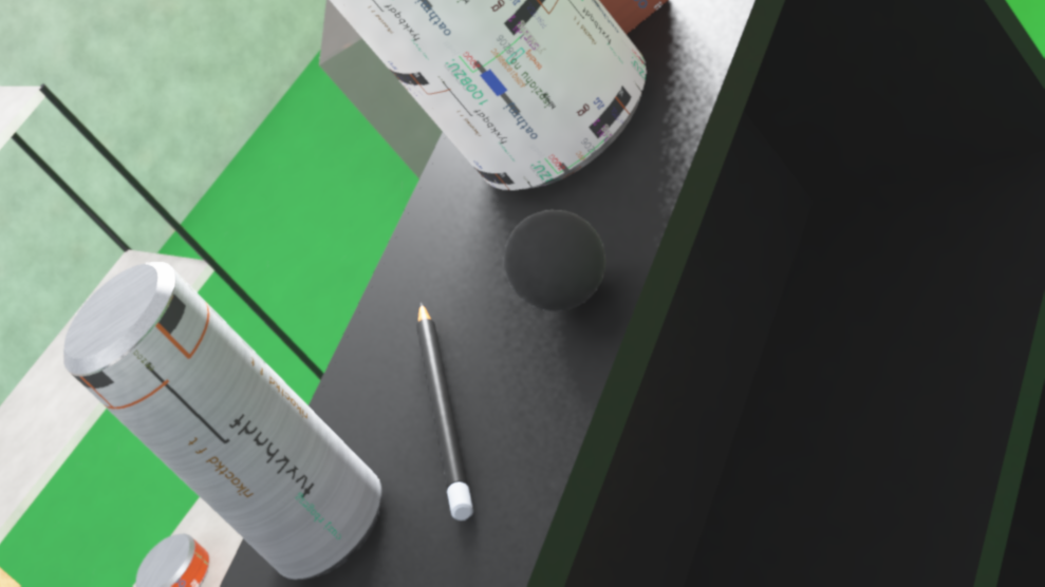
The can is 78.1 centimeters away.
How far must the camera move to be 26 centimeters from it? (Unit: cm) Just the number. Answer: 52.1
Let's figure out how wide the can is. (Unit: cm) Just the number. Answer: 5.2
